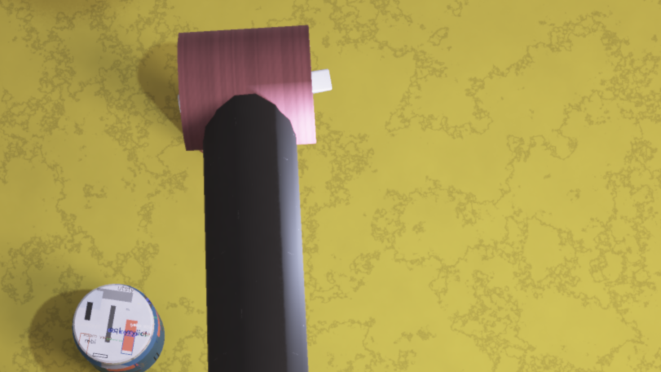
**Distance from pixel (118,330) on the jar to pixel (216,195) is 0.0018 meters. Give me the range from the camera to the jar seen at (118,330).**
About 1.86 meters

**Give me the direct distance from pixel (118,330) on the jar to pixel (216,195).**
0.0018 meters can't be right. It looks like about 0.53 meters.

